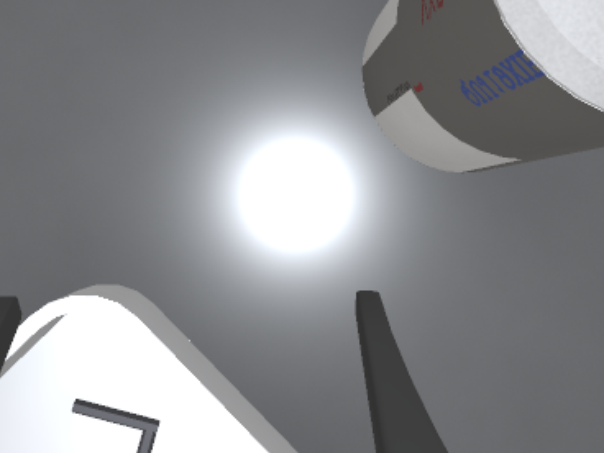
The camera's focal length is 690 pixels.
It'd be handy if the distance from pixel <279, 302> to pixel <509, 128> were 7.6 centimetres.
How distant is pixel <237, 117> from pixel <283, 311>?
The straight-line distance between pixel <283, 311> and pixel <237, 117> is 6.5 centimetres.
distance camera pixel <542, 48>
Pixel <542, 48> sits 11 centimetres from the camera.
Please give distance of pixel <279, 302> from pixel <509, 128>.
In the real scene, pixel <279, 302> and pixel <509, 128> are separated by 10.6 centimetres, point to point.
